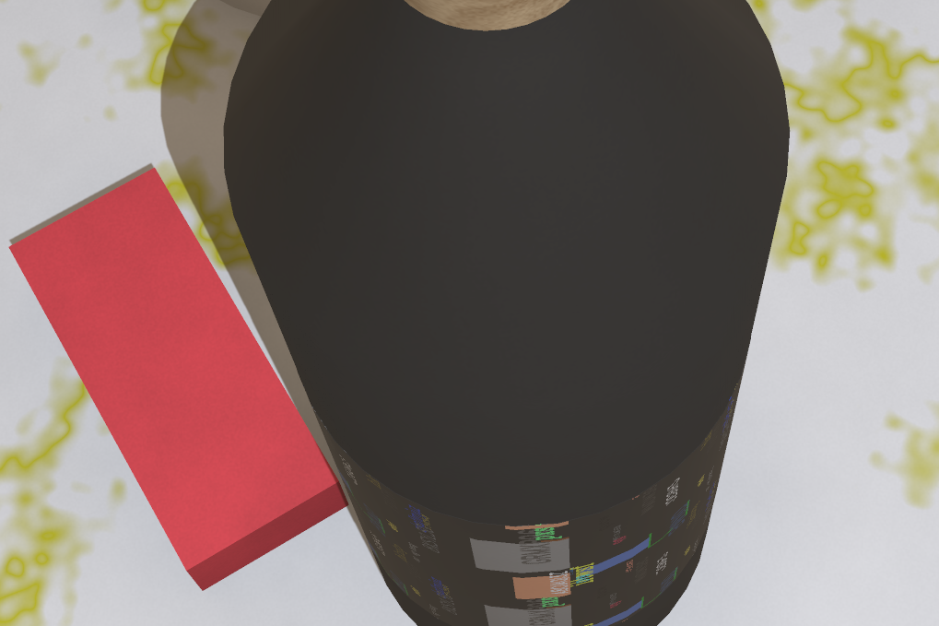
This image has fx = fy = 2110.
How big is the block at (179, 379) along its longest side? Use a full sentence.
The span of the block at (179, 379) along its longest direction is 10.2 cm.
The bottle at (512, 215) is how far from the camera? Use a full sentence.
The z-distance from the camera to the bottle at (512, 215) is 28.8 cm.
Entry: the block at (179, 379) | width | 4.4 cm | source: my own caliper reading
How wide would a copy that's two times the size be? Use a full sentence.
It works out to 8.8 cm.
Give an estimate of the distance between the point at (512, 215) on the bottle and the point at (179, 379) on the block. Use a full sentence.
A string stretched from the point at (512, 215) on the bottle to the point at (179, 379) on the block would measure 27.2 cm.
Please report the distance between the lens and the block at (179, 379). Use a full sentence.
Along the camera's viewing axis, the block at (179, 379) is 55.1 cm out.
